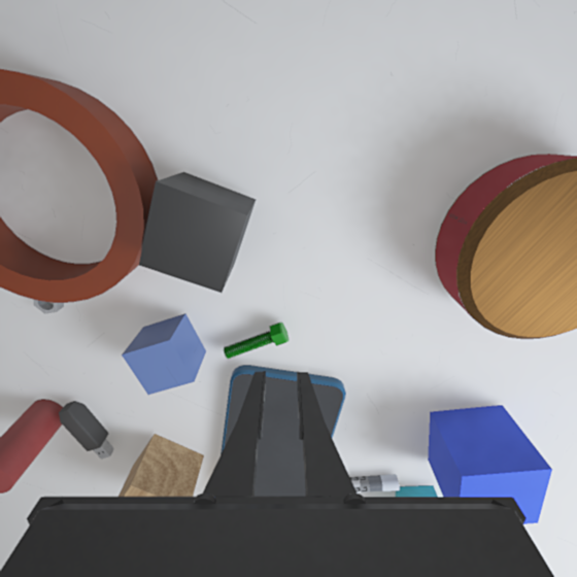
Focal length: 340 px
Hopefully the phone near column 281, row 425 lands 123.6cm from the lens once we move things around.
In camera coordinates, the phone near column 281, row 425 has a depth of 22.4cm.
